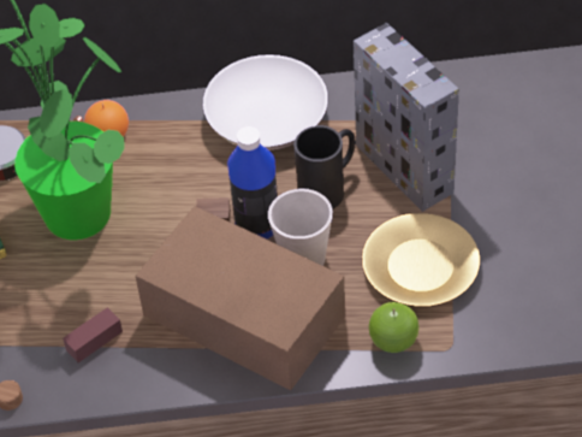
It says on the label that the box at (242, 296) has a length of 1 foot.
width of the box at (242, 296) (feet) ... 0.6
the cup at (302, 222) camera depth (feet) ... 8.5
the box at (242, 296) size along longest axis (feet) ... 1
